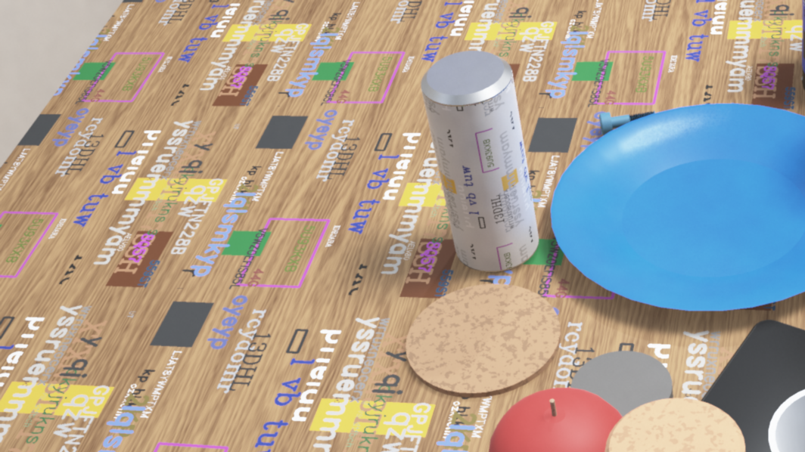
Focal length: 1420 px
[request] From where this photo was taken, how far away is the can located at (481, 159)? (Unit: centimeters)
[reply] Around 82 centimetres.
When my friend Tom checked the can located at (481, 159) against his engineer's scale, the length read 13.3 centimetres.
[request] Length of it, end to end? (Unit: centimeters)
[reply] 13.3 centimetres.
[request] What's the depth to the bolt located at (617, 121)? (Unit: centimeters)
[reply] Around 92.8 centimetres.
